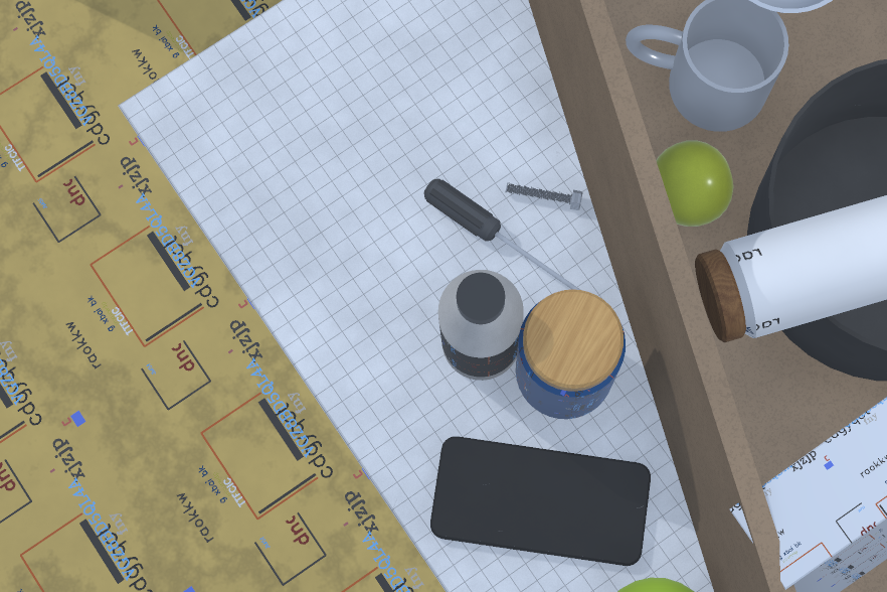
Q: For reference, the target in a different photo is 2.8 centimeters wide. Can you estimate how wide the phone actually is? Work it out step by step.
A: Depth ≈ 117.6 cm
Endpoints: (533, 552), (548, 450)
Apparent span = sqrt((548 - 533)^2 + (552 - 450)^2) = 103 px
Focal length ≈ 1740 px
True span = depth * apparent span / focal length = 117.6 * 103 / 1740 = 7.0 cm
